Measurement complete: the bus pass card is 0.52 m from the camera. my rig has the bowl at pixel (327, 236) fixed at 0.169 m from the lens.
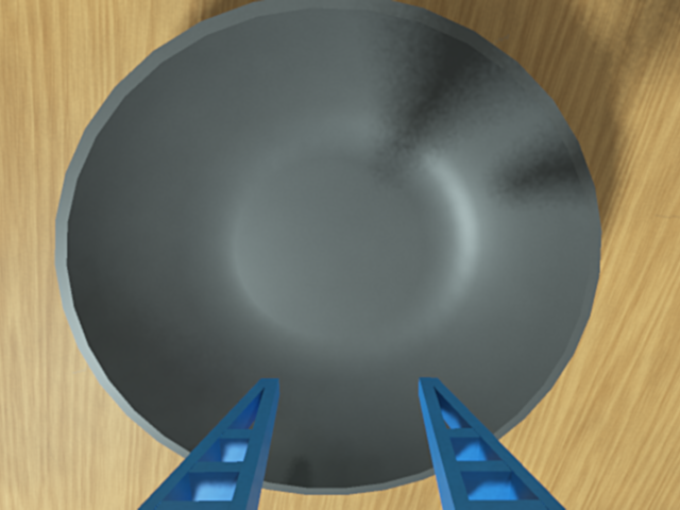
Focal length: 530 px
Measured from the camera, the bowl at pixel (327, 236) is 0.169 m away.
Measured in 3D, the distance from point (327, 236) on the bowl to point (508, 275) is 0.057 m.
